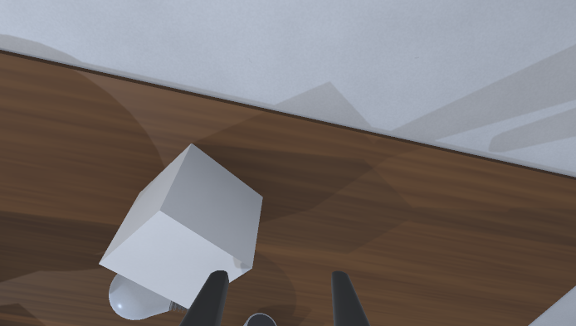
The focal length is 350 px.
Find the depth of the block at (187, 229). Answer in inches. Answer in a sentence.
It's 4.7 inches away.
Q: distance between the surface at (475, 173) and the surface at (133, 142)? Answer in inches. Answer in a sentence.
I get 5.7 inches.
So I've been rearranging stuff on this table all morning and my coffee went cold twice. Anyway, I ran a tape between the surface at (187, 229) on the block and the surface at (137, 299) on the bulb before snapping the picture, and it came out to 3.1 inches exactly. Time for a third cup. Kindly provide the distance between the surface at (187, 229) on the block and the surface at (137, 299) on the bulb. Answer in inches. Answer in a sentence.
I get 3.1 inches.
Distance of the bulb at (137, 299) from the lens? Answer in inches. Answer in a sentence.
The depth is 6.8 inches.
